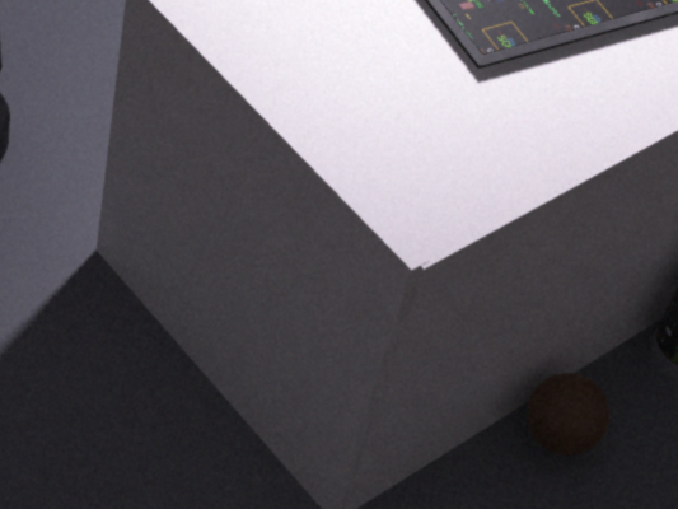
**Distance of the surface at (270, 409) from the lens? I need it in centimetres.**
143 centimetres

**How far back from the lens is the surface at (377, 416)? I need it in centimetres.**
133 centimetres

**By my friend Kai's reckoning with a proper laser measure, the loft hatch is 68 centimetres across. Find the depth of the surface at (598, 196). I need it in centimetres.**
132 centimetres

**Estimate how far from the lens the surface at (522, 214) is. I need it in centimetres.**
125 centimetres

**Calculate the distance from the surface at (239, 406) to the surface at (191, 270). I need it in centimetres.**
12 centimetres

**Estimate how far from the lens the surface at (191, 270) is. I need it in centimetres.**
144 centimetres

